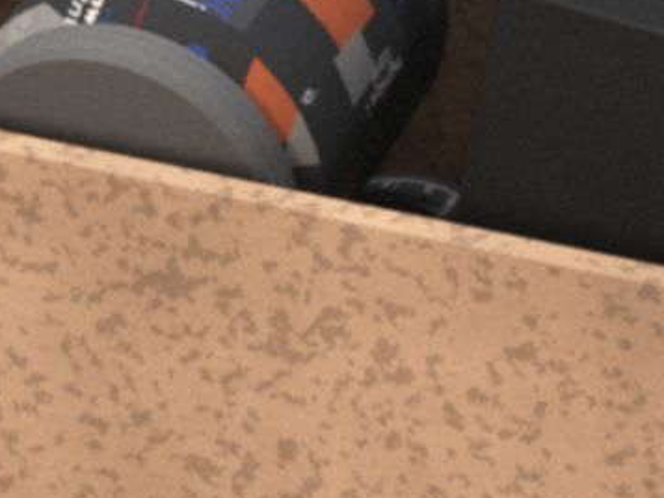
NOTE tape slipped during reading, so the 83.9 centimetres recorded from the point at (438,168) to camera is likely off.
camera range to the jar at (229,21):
94.2 centimetres
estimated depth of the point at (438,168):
108.6 centimetres
